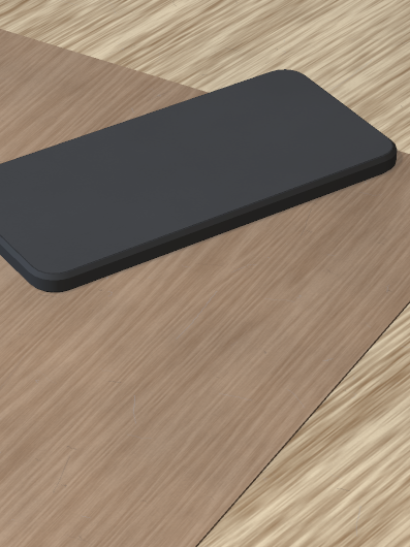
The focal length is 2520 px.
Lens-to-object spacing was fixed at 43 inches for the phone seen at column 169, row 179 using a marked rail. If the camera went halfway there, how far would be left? 21.5 inches.
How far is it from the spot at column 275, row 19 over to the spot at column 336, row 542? Around 15 inches.
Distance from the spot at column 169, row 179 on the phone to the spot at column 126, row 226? Around 1.6 inches.
